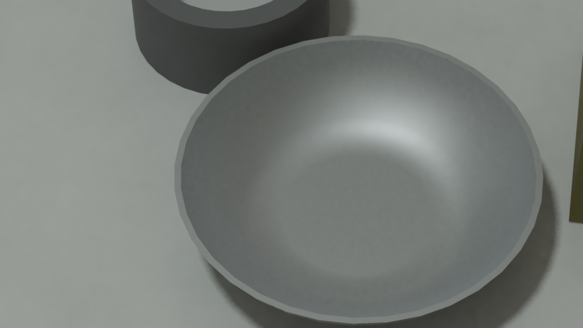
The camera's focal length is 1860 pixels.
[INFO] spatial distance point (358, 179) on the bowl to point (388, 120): 1.4 inches
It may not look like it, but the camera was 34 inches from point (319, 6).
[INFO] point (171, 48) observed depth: 33.9 inches
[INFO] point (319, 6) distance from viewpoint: 34 inches
